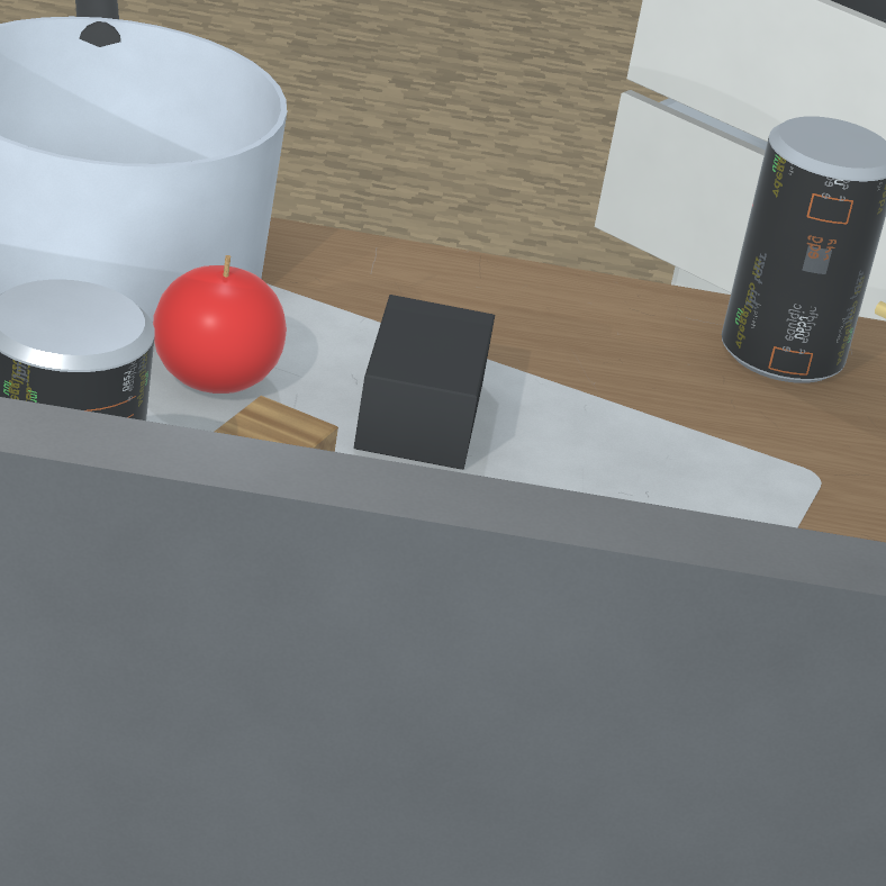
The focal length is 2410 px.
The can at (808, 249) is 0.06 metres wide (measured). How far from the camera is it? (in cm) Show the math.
True span: about 6.0 cm, as given
Edges: (746, 232), (871, 267)
Span in the image = sqrt((871 - 746)^2 + (267 - 232)^2) = 130 px
Distance = focal length * true span / span in the image = 2410 * 6.0 / 130 = 111.2 cm
